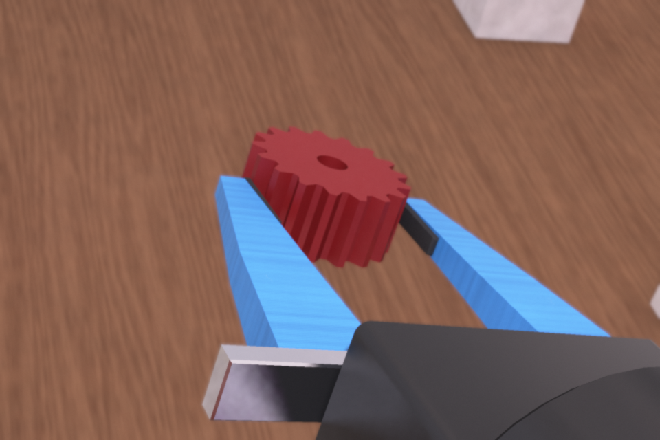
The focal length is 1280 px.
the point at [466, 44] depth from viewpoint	263.2 centimeters.
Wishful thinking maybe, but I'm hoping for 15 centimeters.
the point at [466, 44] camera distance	263.2 centimeters.
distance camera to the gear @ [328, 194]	31.9 centimeters.
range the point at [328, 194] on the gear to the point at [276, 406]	8.4 centimeters.
